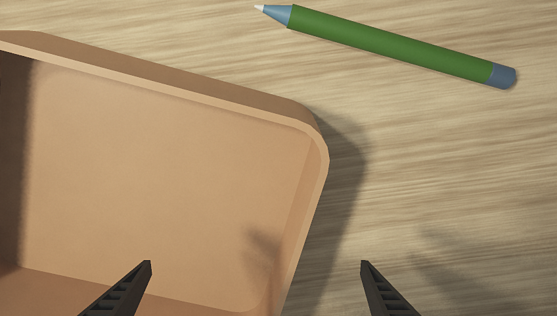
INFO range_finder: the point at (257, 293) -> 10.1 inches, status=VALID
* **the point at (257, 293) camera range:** 10.1 inches
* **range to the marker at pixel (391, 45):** 7.7 inches
